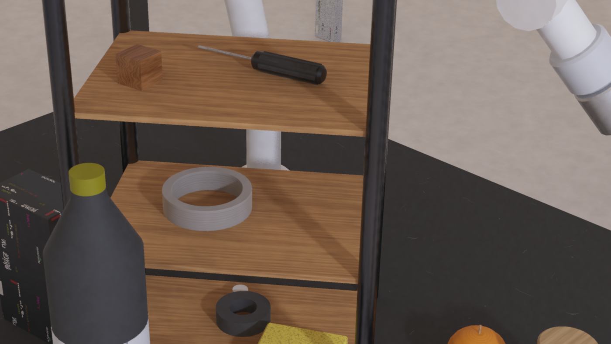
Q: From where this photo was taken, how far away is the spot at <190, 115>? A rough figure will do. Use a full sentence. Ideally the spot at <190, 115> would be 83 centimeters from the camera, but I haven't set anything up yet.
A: The z-distance from the camera to the spot at <190, 115> is 98 centimeters.
